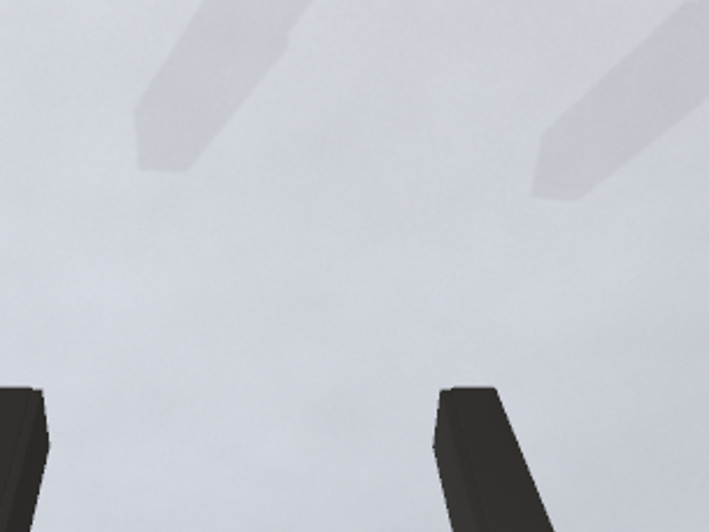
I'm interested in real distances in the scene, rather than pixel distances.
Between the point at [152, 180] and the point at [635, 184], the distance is 0.084 m.
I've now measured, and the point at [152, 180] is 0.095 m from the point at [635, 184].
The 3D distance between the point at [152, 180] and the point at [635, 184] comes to 0.095 m.
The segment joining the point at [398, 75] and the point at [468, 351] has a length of 0.069 m.
